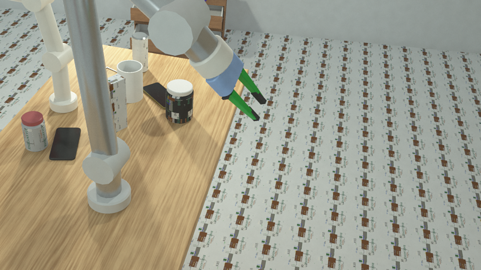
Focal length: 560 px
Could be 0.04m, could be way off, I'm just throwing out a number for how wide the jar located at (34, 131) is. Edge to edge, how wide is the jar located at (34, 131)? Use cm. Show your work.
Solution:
Depth ≈ 150.5 cm
Opposite edges: (23, 133), (45, 129)
Apparent size = √((45 − 23)² + (133 − 129)²) = 22 px
True size = depth × apparent size / focal length = 150.5 × 22 / 560 = 5.9 cm
